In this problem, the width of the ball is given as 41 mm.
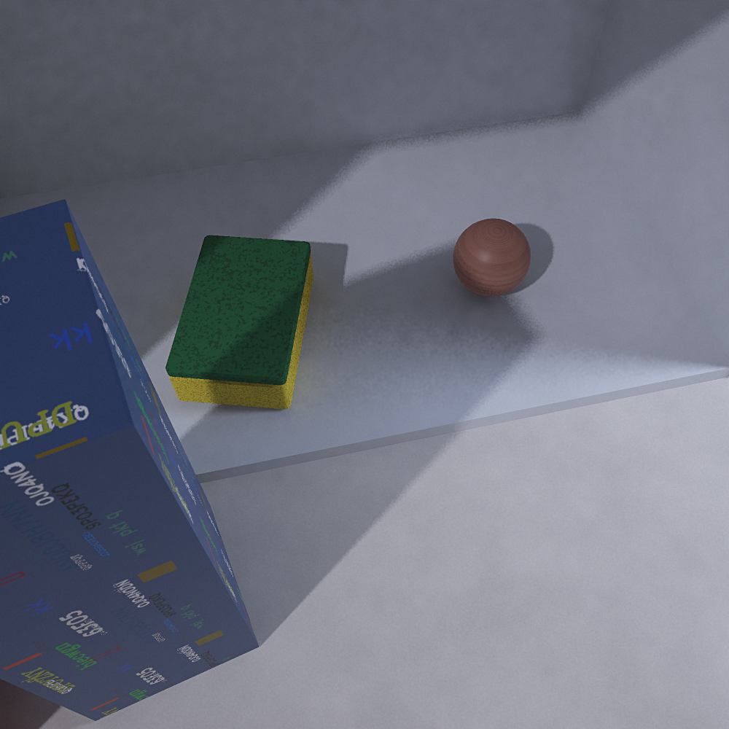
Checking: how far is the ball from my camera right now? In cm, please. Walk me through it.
Actual size ≈ 4.1 cm (as stated)
Edges: (464, 230), (519, 284)
Apparent size = √((519 − 464)² + (284 − 230)²) = 77 px
Focal length ≈ 720 px
Distance from the camera = focal length × actual size / apparent size = 720 × 4.1 / 77 = 38.3 cm
